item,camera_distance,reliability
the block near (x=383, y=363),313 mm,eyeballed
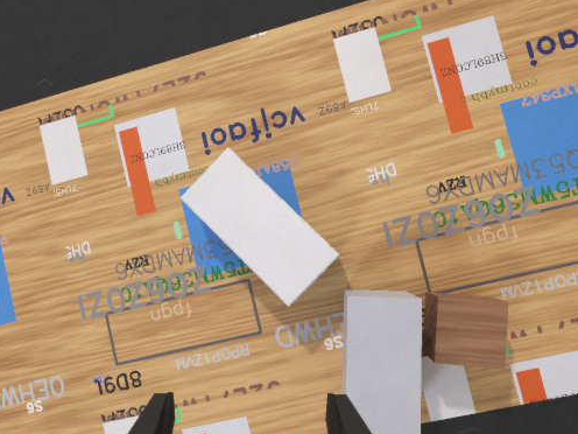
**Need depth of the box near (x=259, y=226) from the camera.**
241 mm.

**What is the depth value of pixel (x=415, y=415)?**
217 mm.

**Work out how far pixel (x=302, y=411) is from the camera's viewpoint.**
263 mm.

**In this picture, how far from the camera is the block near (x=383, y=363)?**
220 mm.

